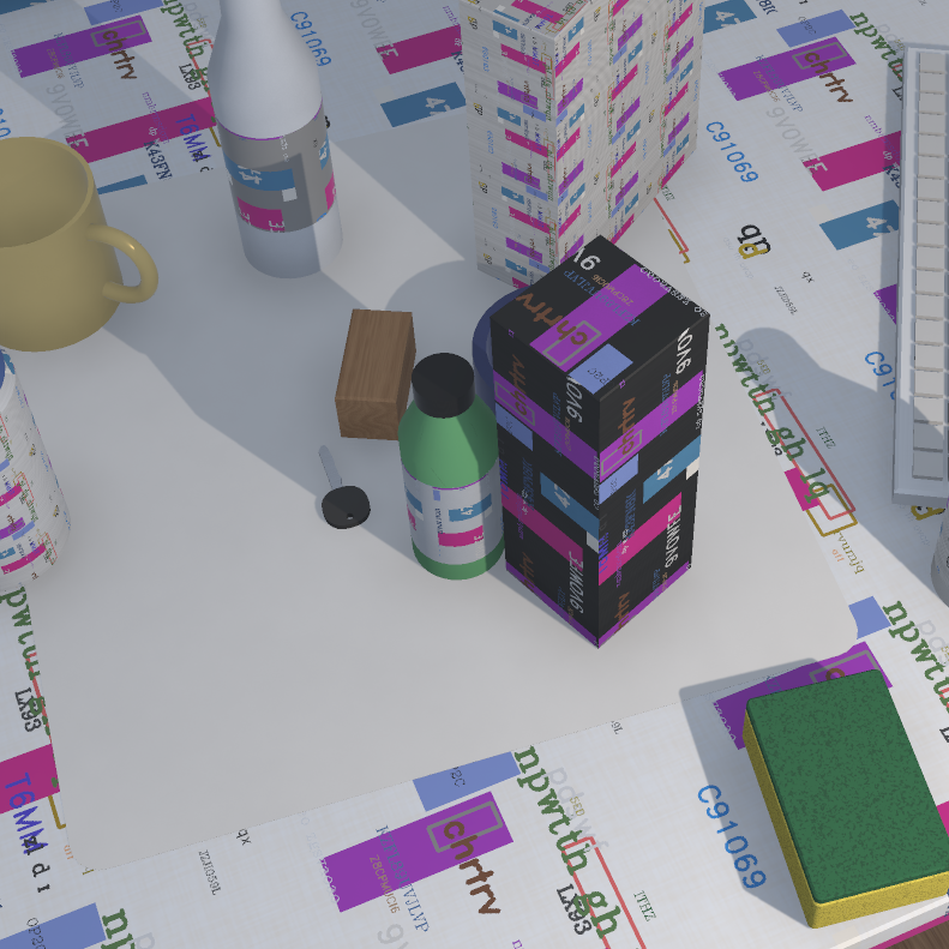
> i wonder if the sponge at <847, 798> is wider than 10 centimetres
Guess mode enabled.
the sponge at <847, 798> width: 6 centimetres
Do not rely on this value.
No.
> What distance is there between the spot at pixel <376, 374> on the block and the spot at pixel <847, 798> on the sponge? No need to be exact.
About 35 centimetres.
